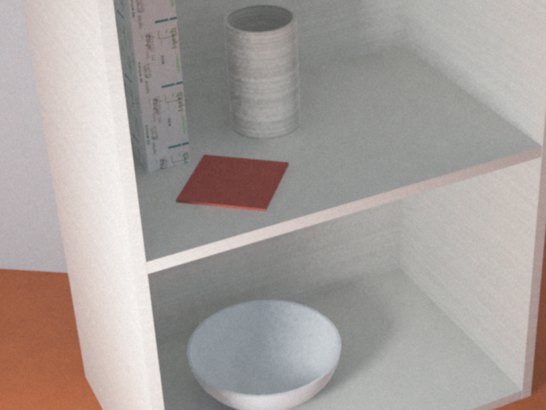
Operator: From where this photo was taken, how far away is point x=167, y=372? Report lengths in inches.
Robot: 51.8 inches
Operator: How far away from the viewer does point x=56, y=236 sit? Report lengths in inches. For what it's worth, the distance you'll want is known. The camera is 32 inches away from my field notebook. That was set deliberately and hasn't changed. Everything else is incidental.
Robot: 58.3 inches
